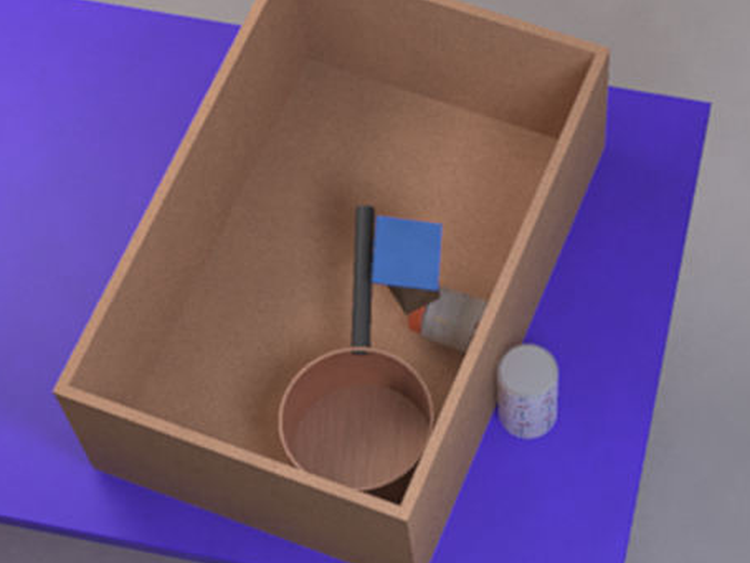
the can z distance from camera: 227 centimeters
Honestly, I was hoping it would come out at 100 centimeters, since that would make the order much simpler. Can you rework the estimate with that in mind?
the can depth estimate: 227 centimeters
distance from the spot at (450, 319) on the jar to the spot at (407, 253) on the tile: 10 centimeters
